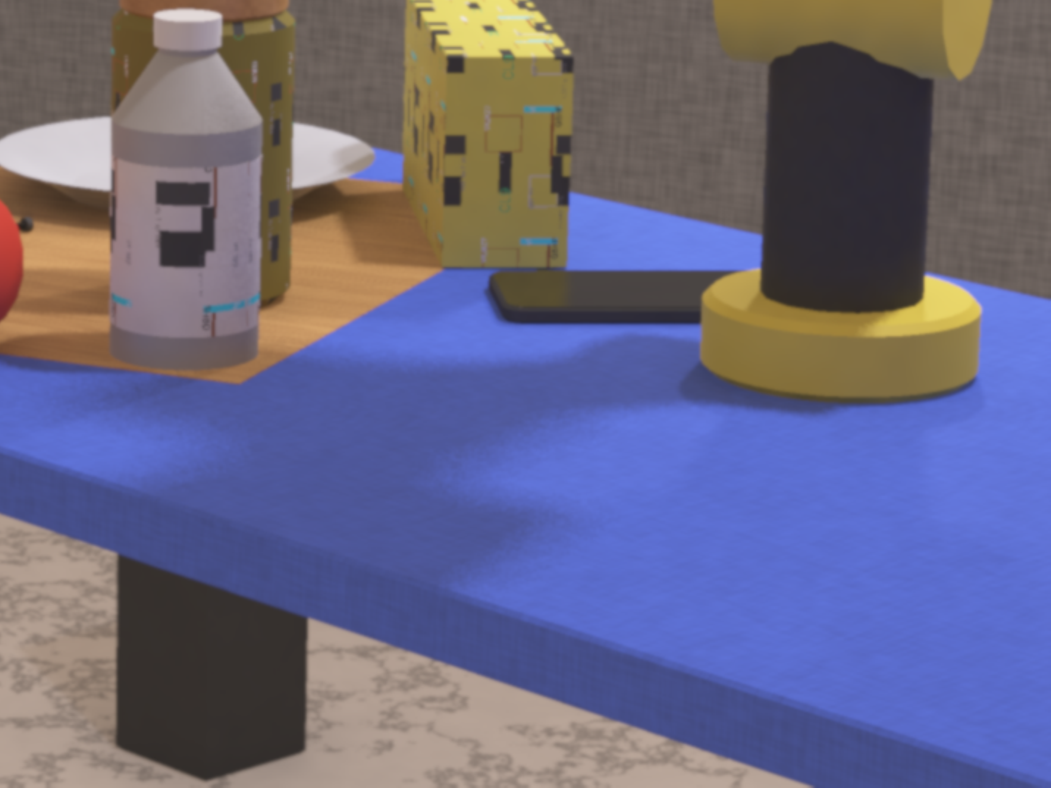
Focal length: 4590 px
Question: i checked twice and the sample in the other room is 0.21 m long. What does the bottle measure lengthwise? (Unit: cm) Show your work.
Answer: Depth ~ 203.0 cm
Opposite edges: (183, 369), (188, 11)
Size in the image = sqrt((188 - 183)**2 + (369 - 11)**2) = 358 px
True size = depth * size in the image / focal length = 203.0 * 358 / 4590 = 15.8 cm
